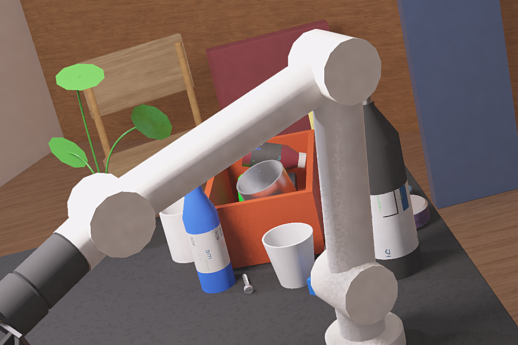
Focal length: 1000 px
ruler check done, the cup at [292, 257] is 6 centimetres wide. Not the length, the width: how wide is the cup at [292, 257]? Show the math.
Actual size ~ 6.0 cm (from the question)
Answer: 6.0 cm
